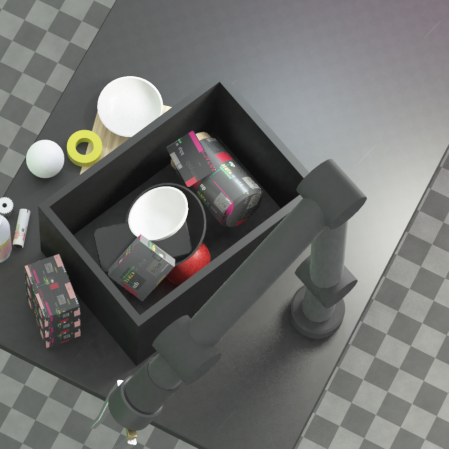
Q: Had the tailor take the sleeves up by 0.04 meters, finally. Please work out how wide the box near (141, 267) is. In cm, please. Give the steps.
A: Depth ≈ 408.4 cm
Endpoints: (124, 287), (159, 247)
Span in the image = sqrt((159 - 124)^2 + (287 - 247)^2) = 53 px
Focal length ≈ 2530 px
Real span = depth * span in the image / focal length = 408.4 * 53 / 2530 = 8.6 cm
